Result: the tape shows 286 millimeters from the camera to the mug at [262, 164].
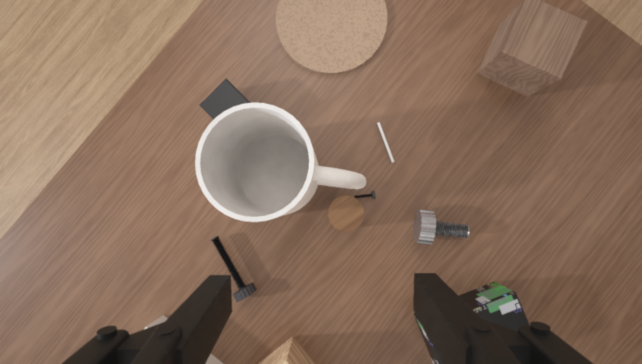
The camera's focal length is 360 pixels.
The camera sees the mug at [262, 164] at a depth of 286 millimeters.
